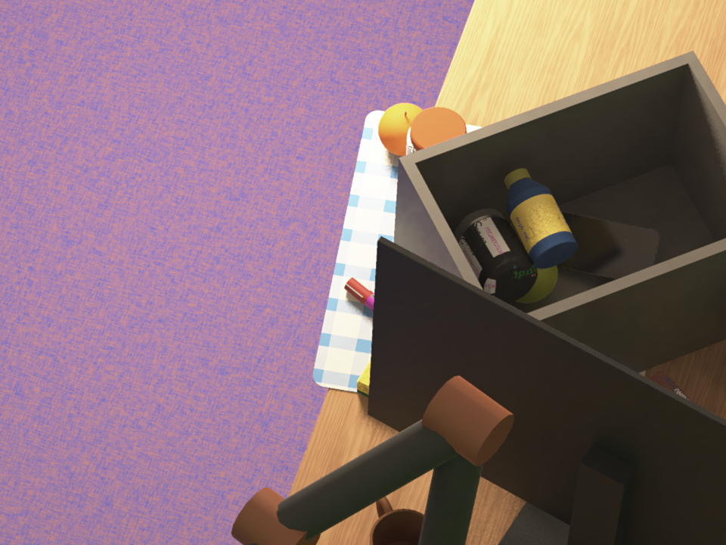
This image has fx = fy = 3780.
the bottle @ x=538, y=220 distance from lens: 14.3 feet
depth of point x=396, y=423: 14.1 feet
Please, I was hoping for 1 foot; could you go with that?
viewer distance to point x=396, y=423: 14.1 feet
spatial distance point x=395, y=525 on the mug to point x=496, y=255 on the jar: 1.1 feet
